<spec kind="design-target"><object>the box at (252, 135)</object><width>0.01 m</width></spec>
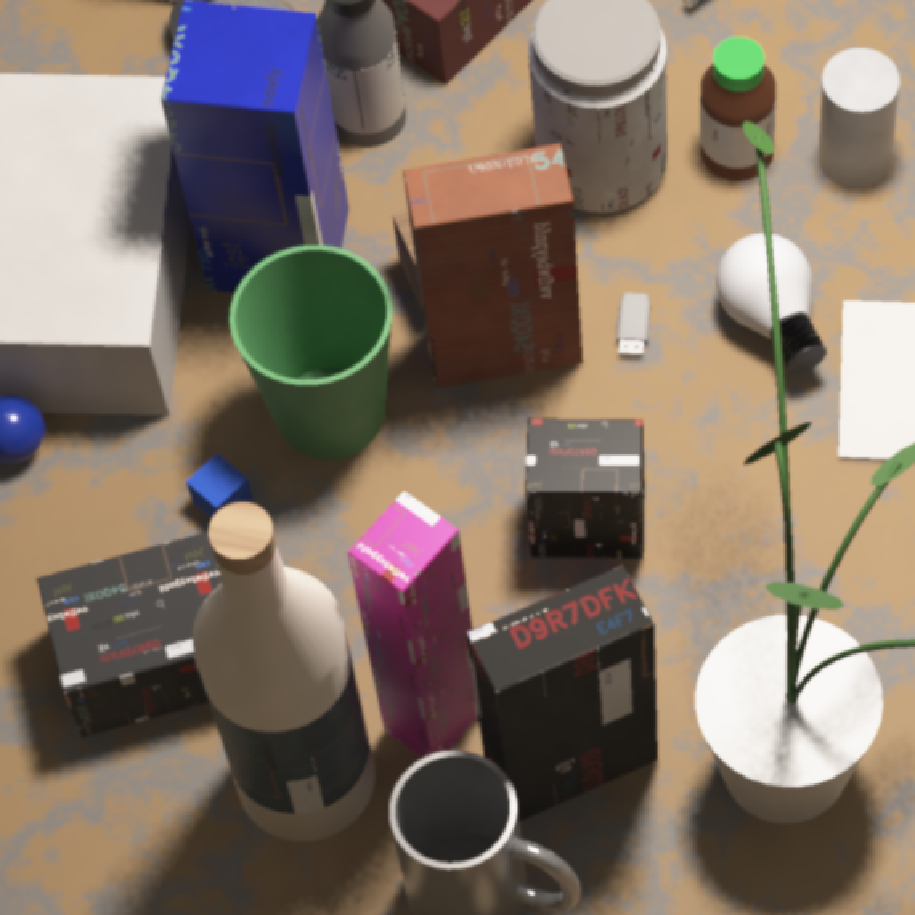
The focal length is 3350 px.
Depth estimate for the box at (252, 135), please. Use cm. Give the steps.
Real size ≈ 9.5 cm
Opposite edges: (174, 152), (334, 125)
Apparent size = √((334 − 174)² + (152 − 125)²) = 162 px
Distance from the camera = focal length × real size / apparent size = 3350 × 9.5 / 162 = 196.5 cm
